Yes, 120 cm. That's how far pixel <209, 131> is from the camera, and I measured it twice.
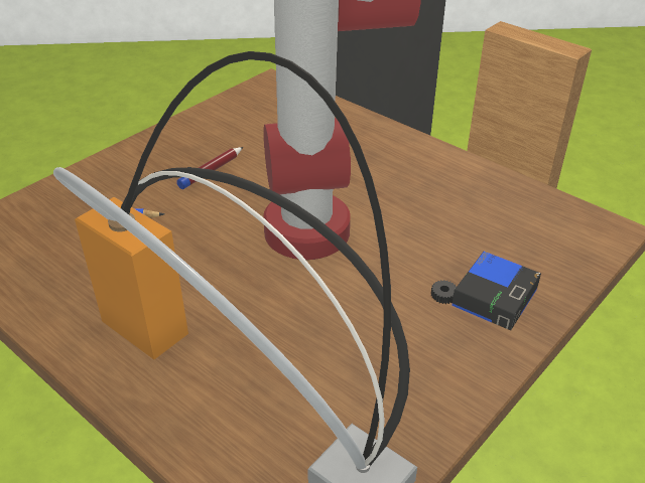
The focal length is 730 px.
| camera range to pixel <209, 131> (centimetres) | 120 |
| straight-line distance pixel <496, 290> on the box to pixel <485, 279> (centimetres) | 2.2 |
